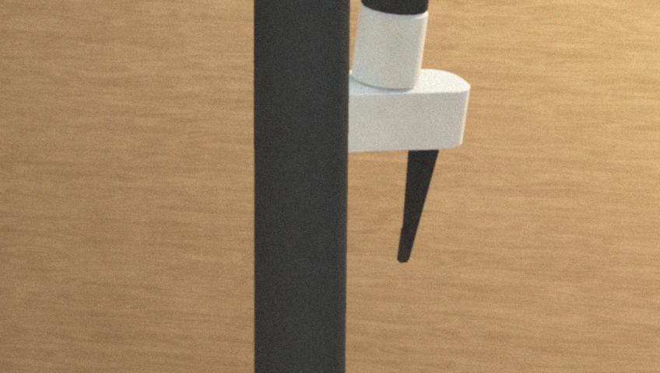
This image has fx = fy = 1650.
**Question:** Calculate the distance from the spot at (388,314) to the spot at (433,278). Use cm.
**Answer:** 15.4 centimetres.

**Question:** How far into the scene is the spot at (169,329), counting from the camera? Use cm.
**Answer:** 443.4 centimetres.

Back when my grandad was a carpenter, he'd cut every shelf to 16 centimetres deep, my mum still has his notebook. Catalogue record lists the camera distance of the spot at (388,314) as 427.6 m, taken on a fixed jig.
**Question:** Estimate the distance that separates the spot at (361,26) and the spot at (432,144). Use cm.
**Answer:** 10.3 centimetres.

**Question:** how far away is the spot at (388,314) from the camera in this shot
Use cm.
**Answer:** It looks closer to 427.6 centimetres, so I'd double-check that 427.6 m.

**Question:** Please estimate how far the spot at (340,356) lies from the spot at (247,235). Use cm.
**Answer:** 349.8 centimetres.

